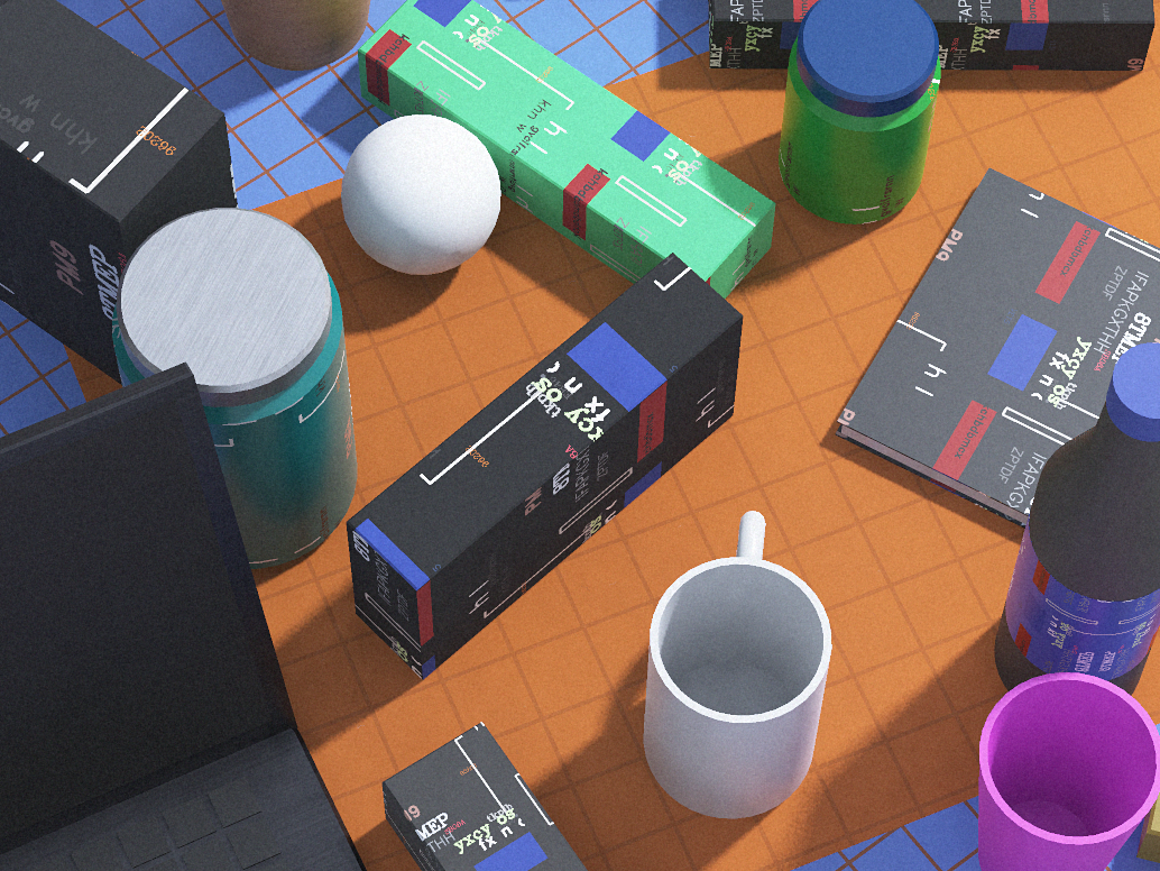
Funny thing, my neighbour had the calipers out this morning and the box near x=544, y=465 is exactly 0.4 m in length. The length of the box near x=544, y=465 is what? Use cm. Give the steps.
Physical size = 40.0 cm (as stated)
There's nothing to calculate: the length is 40.0 cm.
